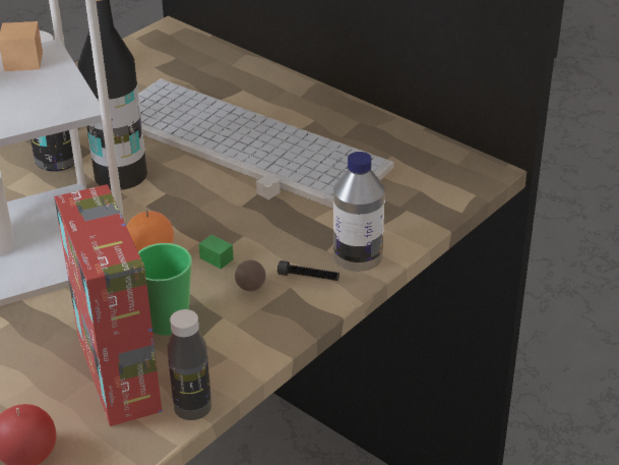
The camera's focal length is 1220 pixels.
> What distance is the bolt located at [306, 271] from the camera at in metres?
1.56m
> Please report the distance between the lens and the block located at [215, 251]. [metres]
1.58m
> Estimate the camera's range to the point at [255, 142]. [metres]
1.79m
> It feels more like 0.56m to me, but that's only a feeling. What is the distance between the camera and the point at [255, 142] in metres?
1.79m
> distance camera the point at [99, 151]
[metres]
1.7m
